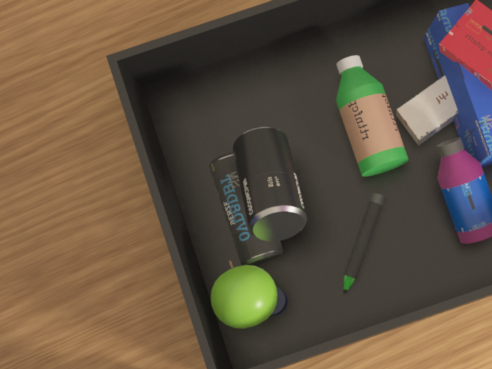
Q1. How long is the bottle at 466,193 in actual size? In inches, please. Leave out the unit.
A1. 4.9

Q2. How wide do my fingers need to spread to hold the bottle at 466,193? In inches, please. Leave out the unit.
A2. 2.1

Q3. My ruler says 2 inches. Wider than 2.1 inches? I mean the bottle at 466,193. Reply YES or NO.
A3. NO.

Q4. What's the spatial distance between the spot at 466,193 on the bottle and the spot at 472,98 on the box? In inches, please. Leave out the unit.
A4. 4.2

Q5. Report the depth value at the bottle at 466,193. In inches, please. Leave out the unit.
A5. 45.1

